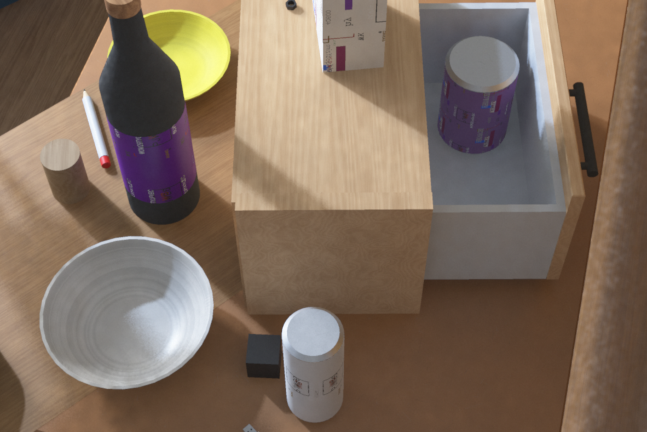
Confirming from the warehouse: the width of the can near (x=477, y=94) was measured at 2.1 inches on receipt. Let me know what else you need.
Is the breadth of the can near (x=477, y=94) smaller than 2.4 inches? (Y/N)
Y
